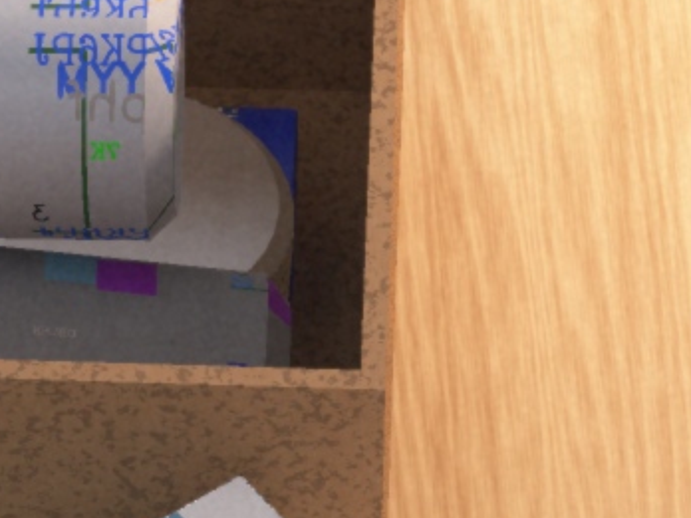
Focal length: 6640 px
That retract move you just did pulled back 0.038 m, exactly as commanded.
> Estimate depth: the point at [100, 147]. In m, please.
1.49 m
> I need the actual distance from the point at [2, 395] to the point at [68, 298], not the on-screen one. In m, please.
0.1 m
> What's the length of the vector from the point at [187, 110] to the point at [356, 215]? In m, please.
0.1 m
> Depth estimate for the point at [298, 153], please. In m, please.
1.75 m
